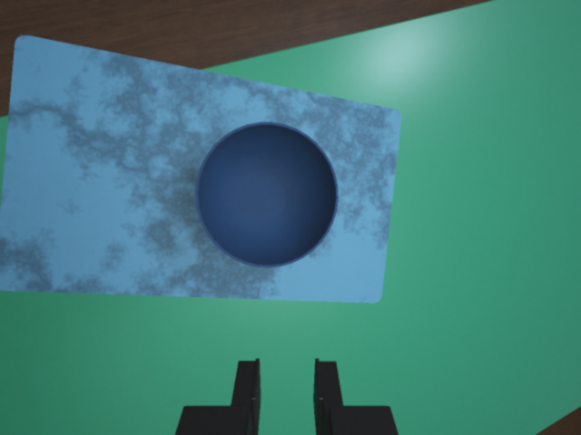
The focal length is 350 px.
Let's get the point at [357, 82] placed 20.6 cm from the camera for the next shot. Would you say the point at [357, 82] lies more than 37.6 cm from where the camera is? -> yes
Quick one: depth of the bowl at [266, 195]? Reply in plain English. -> The range from the camera to the bowl at [266, 195] is 46.1 cm.
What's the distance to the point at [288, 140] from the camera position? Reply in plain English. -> The range from the camera to the point at [288, 140] is 43.1 cm.
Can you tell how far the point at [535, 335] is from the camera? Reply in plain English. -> Seen from the camera, the point at [535, 335] lies at a depth of 60 cm.
